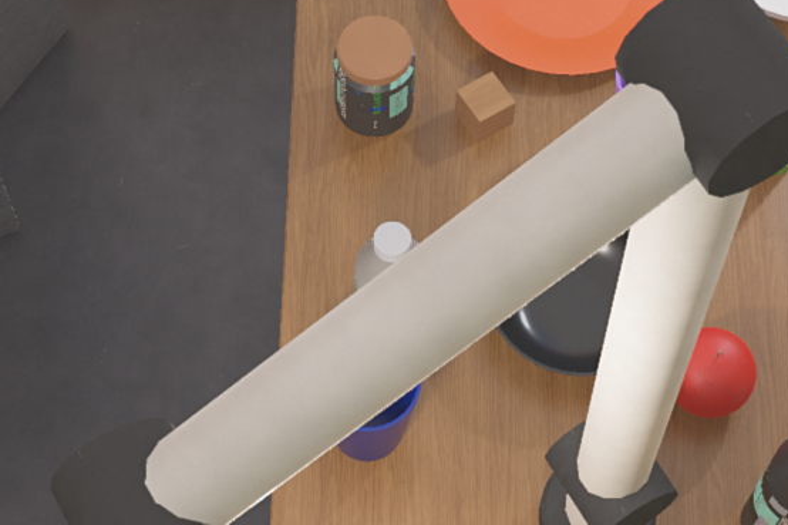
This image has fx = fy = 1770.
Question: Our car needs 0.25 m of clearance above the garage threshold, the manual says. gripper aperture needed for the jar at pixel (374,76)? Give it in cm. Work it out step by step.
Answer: Distance ~ 157.6 cm
Edges: (334, 76), (413, 76)
Size in pixels = 413 - 334 = 79 px
Real size = distance * size in pixels / focal length = 157.6 * 79 / 1770 = 7.0 cm
